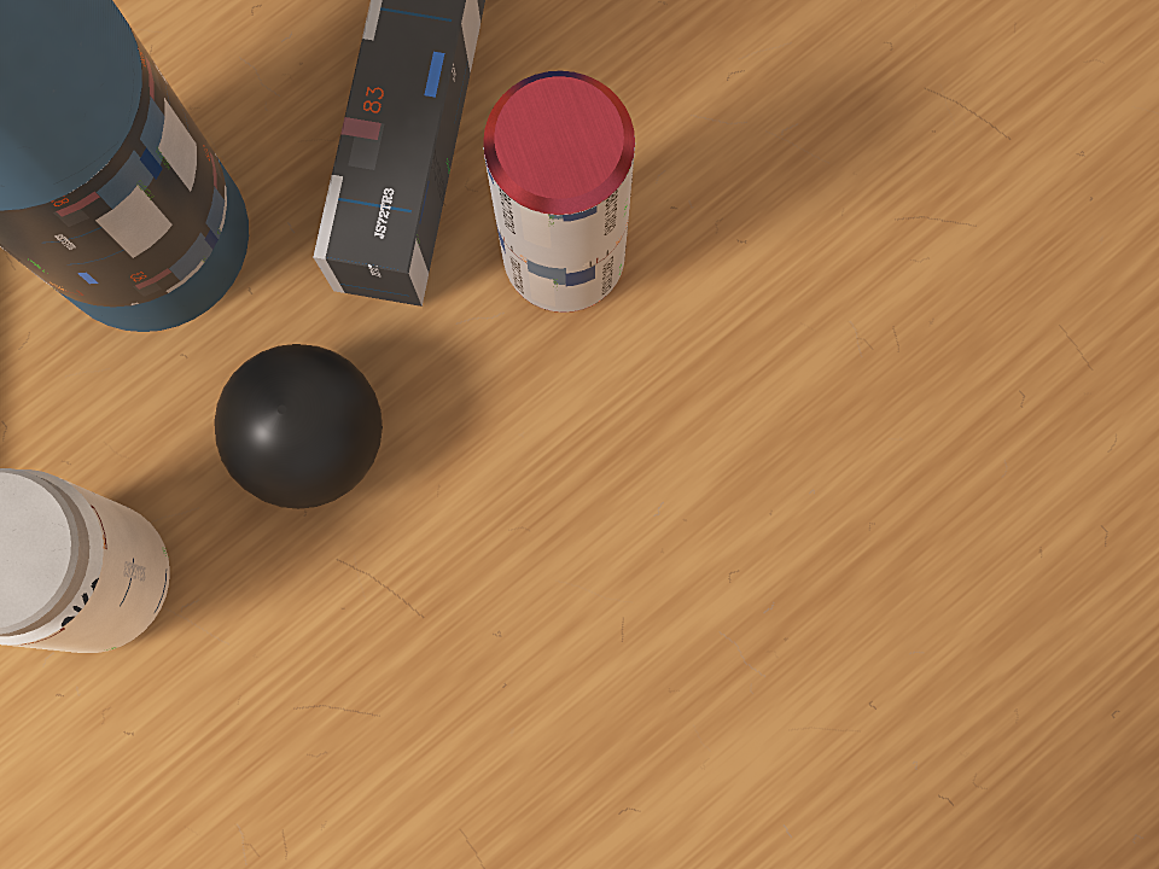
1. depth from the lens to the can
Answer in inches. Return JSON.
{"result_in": 19.3}
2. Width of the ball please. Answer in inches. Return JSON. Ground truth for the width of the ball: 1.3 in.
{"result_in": 1.3}
